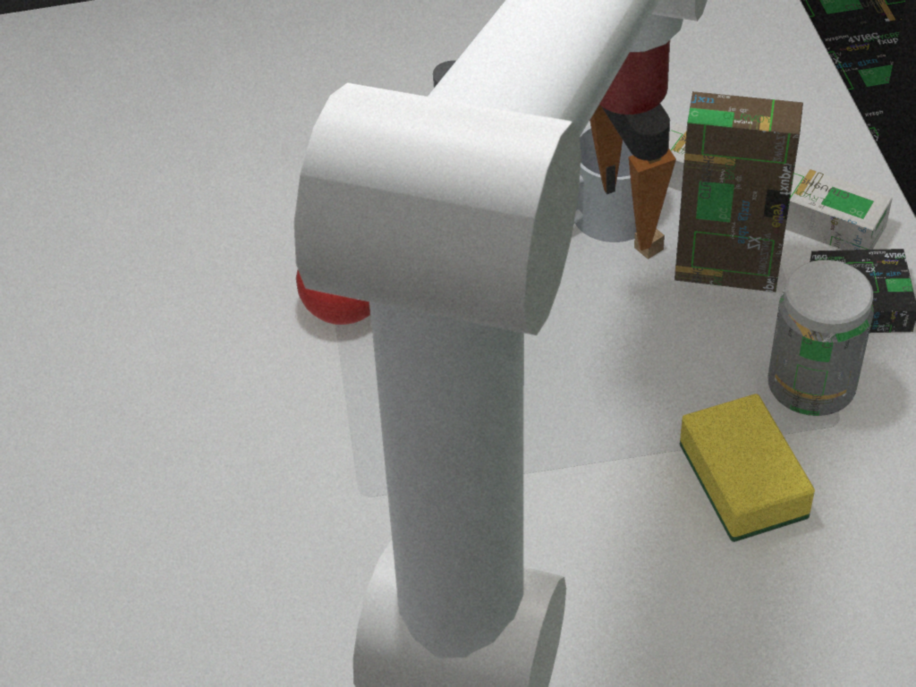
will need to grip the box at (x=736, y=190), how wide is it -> 0.09 m
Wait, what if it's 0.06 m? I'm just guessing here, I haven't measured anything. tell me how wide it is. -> 0.09 m
